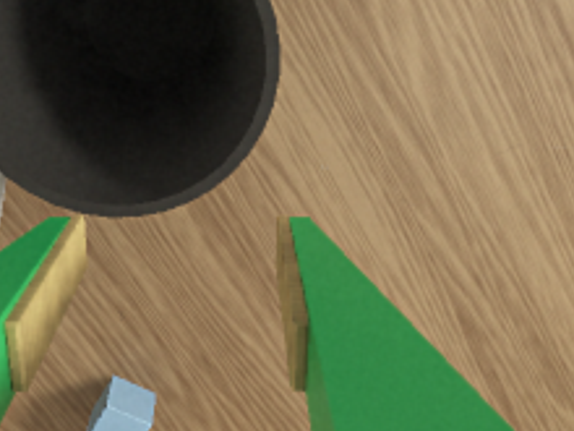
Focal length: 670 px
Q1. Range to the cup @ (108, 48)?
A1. Approximately 8.6 inches

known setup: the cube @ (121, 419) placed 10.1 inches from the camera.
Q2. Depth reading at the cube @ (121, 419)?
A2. 10.1 inches

